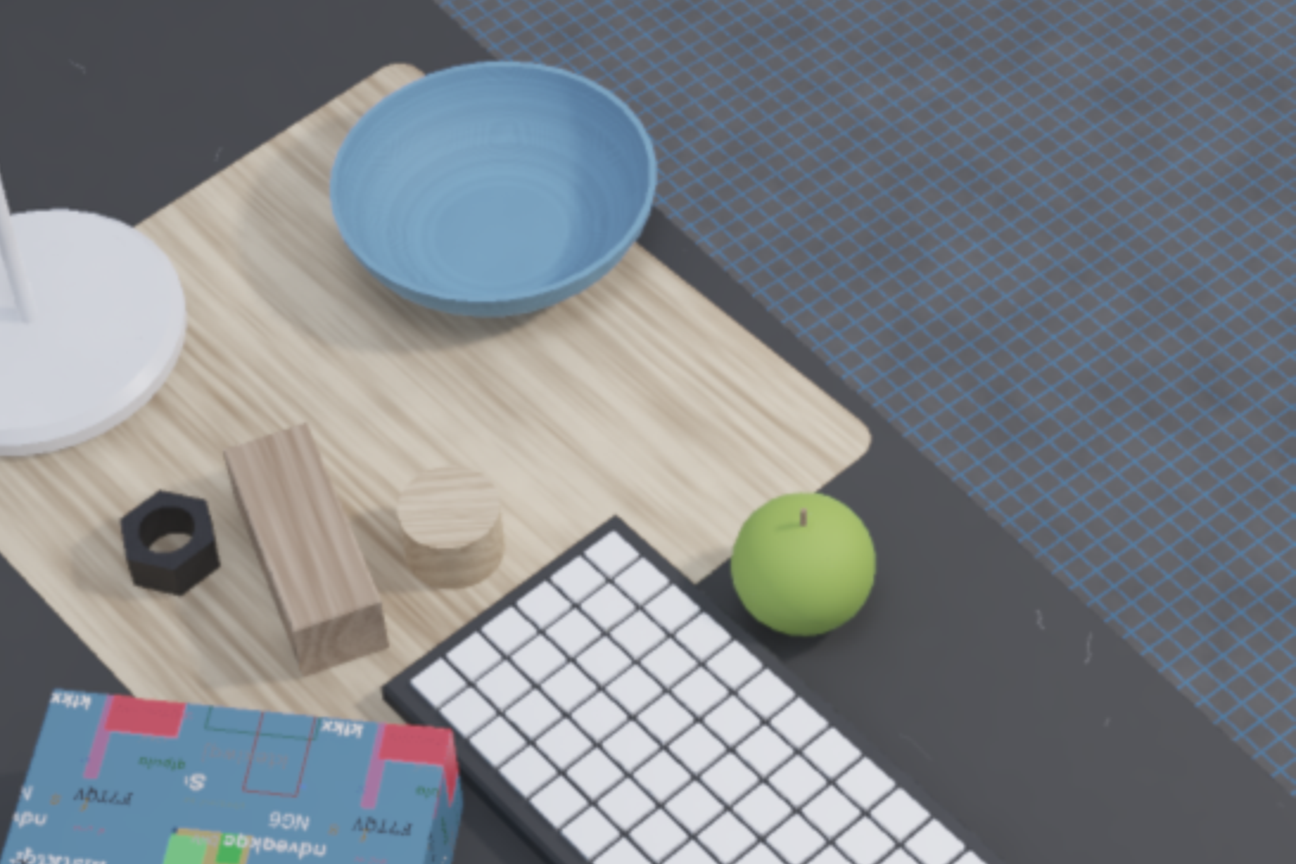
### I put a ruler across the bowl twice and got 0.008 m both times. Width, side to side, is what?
About 0.15 m, going by the photo. Is 0.008 m a typo?

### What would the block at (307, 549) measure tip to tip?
I make the block at (307, 549) about 0.108 m.

